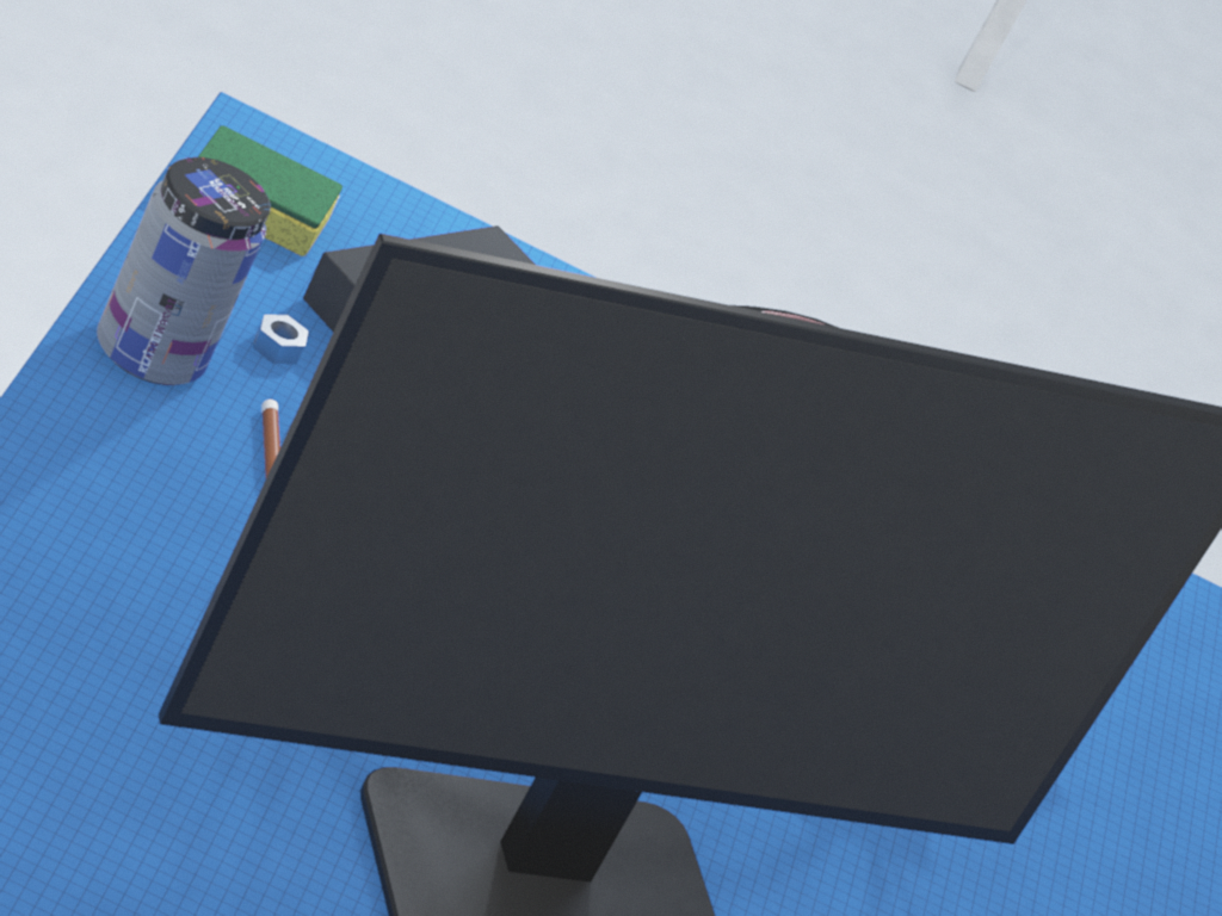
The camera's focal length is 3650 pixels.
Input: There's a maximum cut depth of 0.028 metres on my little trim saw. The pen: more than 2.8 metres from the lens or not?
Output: no
